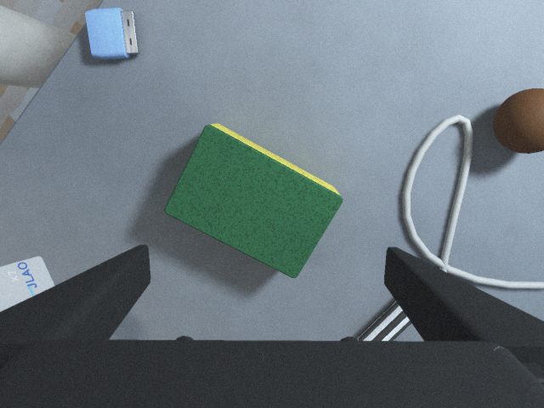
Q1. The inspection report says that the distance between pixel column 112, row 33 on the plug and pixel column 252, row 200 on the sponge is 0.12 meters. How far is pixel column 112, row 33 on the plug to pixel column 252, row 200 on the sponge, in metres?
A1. 0.12 meters

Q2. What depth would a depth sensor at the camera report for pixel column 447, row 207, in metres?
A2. Around 0.234 meters

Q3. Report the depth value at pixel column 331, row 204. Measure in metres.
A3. Around 0.202 meters

